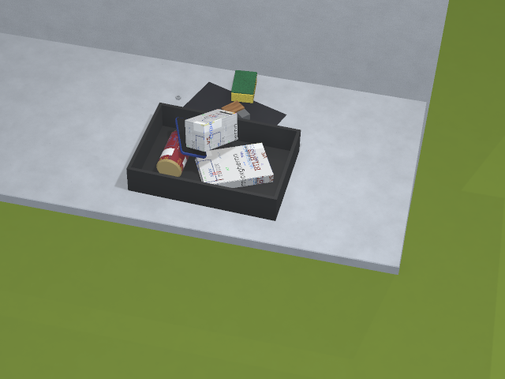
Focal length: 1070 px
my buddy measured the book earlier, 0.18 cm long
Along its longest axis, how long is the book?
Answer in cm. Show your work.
0.18 cm can't be right, so I'll go by the picture.
Depth ≈ 271.8 cm
Endpoints: (199, 172), (269, 162)
Size in the image = √((269 − 199)² + (172 − 162)²) = 71 px
Physical size = depth × size in the image / focal length = 271.8 × 71 / 1070 = 18.0 cm
